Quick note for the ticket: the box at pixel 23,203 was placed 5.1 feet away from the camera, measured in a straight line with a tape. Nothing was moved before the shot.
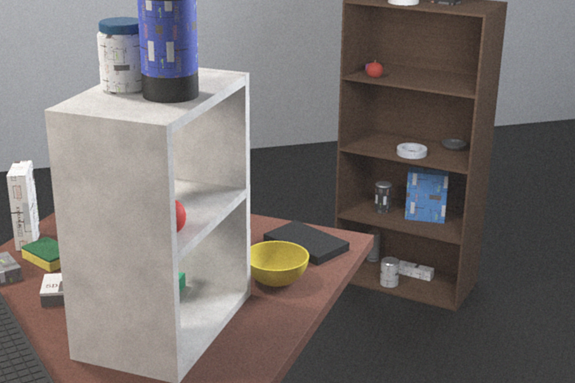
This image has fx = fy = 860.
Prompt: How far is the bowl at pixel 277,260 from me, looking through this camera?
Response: 5 feet from the camera.

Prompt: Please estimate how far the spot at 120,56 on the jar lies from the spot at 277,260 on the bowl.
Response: Straight line: 1.7 feet.

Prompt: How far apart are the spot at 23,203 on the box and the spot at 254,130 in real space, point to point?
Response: It comes to 9.5 feet.

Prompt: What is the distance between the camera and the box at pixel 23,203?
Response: 5.1 feet from the camera.

